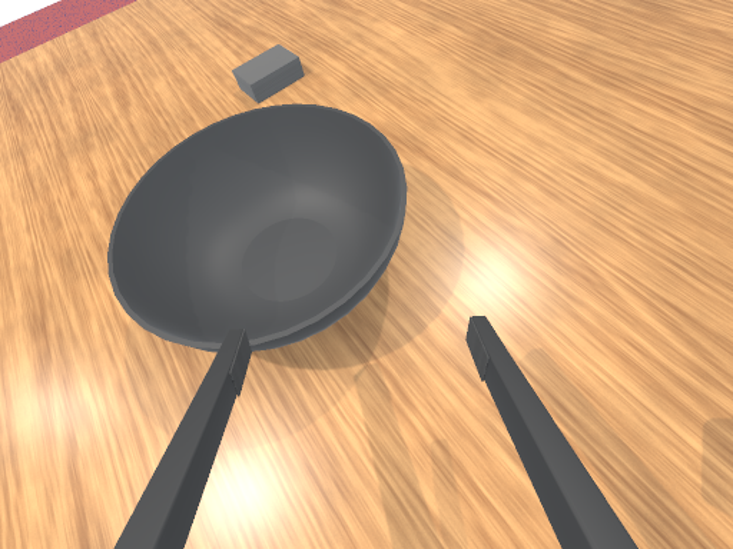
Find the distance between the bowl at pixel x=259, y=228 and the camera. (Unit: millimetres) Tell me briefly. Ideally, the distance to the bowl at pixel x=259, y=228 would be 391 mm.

The depth is 295 mm.

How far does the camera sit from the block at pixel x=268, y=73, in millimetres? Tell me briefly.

Its depth is about 376 mm.

